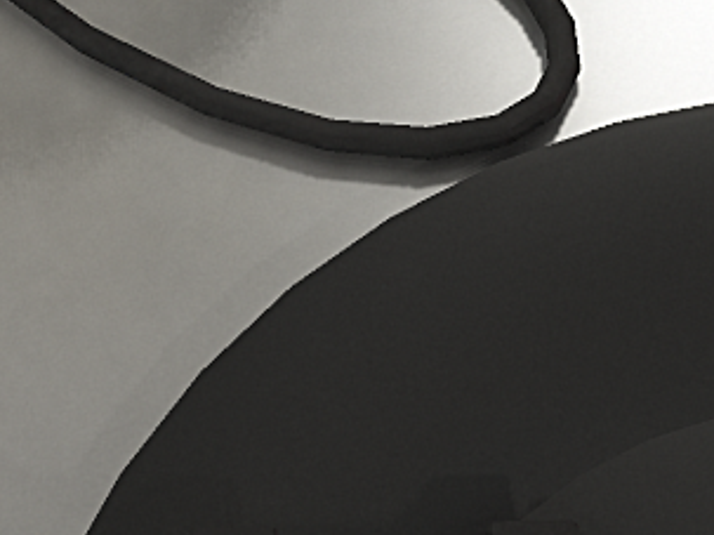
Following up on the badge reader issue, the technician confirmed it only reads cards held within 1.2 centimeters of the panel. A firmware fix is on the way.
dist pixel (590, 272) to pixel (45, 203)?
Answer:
9.4 centimeters
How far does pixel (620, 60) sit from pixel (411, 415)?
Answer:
7.5 centimeters
